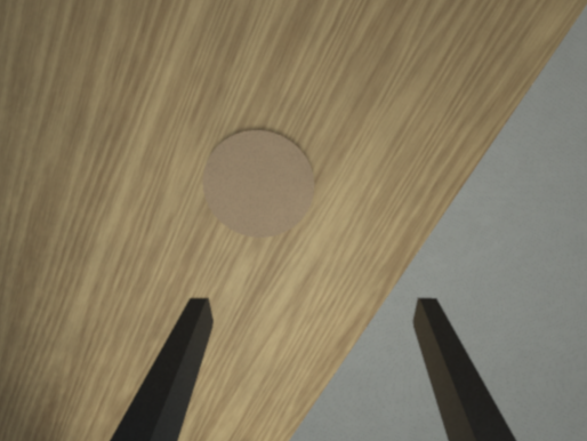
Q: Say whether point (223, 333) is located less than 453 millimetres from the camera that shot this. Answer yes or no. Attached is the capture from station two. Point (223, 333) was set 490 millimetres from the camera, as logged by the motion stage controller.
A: No
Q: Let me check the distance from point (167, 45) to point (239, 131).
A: 109 millimetres
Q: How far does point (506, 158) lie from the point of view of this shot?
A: Depth: 1558 millimetres.
